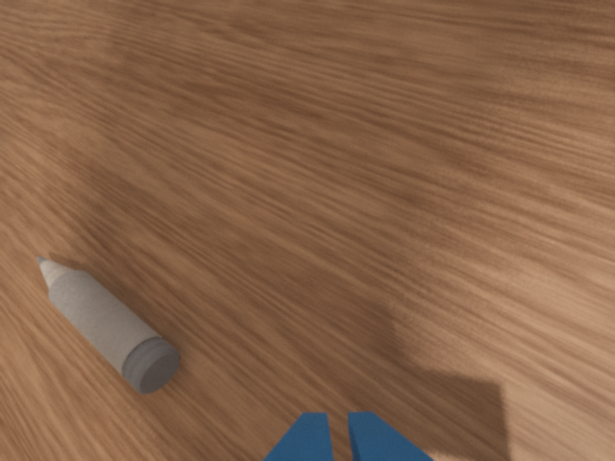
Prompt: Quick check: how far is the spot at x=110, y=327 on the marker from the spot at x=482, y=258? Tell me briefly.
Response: Just about 13.8 centimeters.

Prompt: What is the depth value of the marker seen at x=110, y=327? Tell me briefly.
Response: 14 centimeters or so.

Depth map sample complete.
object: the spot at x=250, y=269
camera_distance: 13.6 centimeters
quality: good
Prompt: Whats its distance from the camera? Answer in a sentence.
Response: The depth is 13.6 centimeters.

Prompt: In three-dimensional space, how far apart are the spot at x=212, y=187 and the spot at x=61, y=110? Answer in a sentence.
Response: It comes to 13.5 centimeters.

